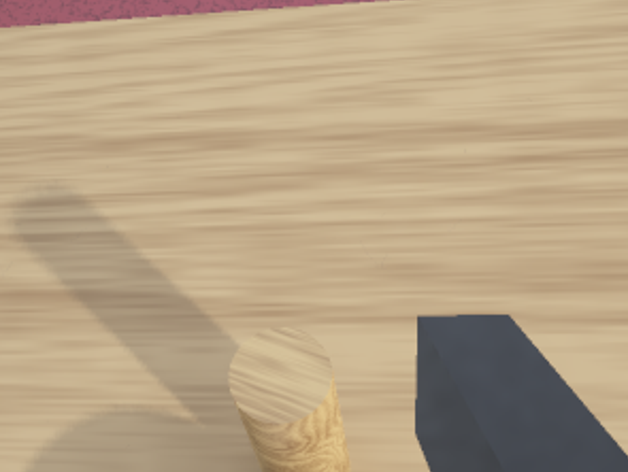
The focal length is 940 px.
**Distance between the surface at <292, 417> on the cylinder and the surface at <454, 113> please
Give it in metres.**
0.195m

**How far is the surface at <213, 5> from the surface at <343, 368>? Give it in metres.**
0.216m

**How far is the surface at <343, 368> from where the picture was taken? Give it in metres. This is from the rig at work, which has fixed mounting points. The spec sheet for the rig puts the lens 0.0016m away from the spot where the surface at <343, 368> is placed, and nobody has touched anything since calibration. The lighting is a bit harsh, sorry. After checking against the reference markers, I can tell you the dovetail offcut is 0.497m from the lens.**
Roughly 0.352m. The 0.0016m figure must have the wrong number or unit.

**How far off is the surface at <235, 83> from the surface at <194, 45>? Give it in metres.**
0.036m

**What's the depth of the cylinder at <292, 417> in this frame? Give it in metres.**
0.265m

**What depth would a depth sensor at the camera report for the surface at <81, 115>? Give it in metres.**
0.438m

